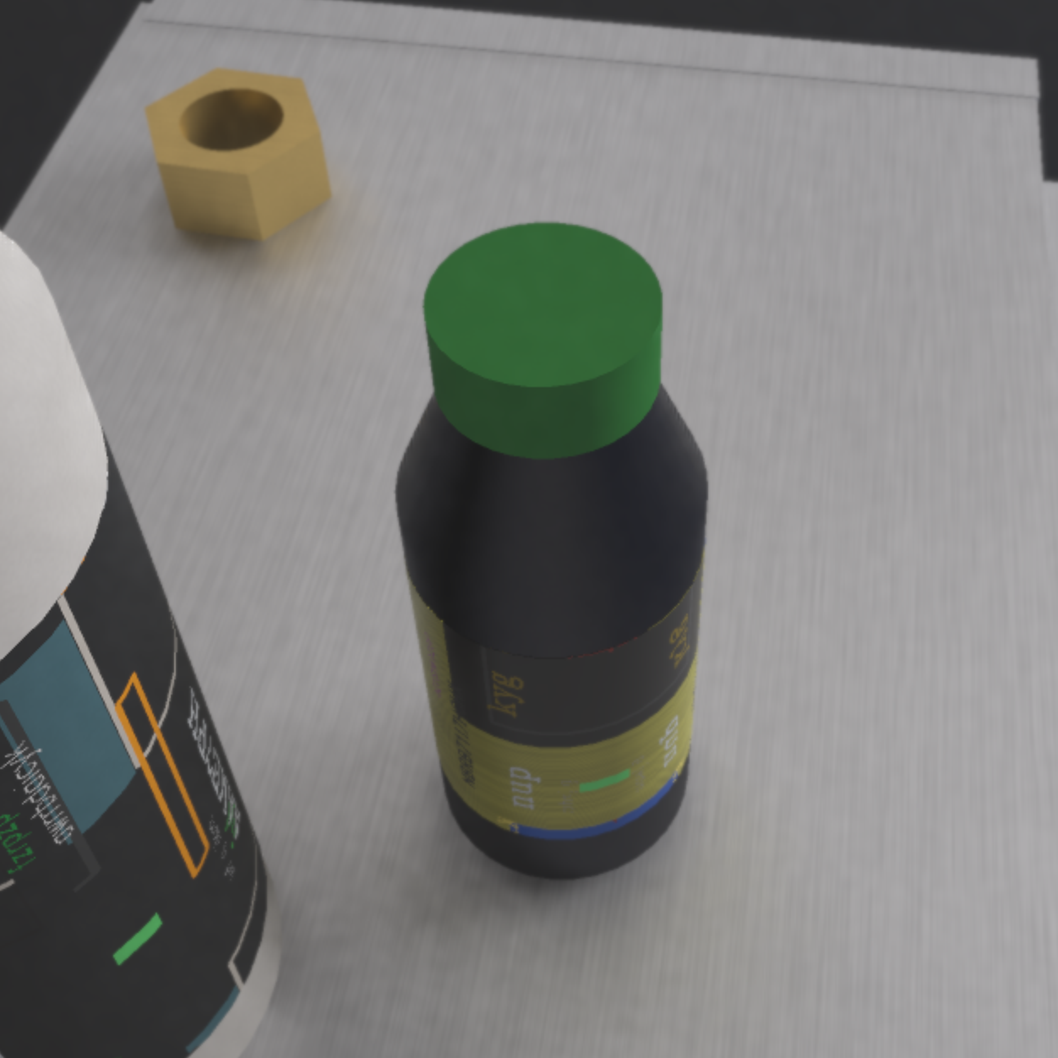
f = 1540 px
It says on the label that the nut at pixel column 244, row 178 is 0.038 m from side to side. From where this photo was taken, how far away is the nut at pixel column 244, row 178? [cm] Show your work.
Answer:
Real span = 3.8 cm (your figure)
Edges: (160, 176), (320, 132)
Span in the image = sqrt((320 - 160)**2 + (176 - 132)**2) = 166 px
Depth = focal length * real span / span in the image = 1540 * 3.8 / 166 = 35.3 cm
